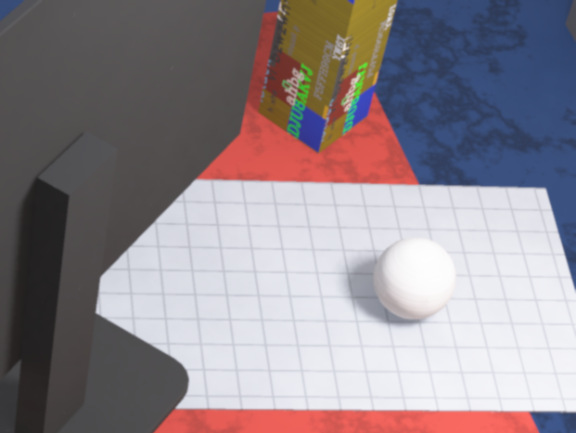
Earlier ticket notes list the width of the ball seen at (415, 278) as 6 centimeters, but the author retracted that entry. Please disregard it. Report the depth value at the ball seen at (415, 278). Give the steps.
True size ≈ 6.4 cm
Edge pixels: (374, 278), (454, 278)
Apparent size = 454 - 374 = 80 px
Focal length ≈ 1960 px
Depth = focal length · true size / apparent size = 1960 · 6.4 / 80 = 156.8 cm
